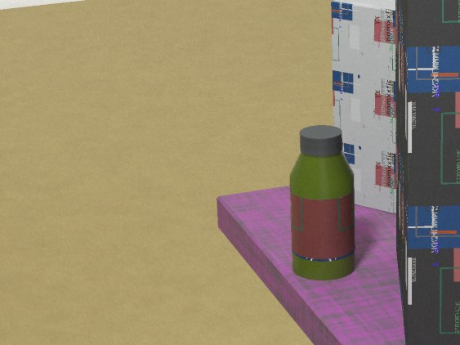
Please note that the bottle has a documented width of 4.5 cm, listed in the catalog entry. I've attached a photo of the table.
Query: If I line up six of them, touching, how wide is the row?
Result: Going by the figure you gave, it's 27 cm.
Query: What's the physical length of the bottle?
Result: It's 11 cm long.
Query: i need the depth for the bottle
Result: The camera is 109.4 cm from the bottle.
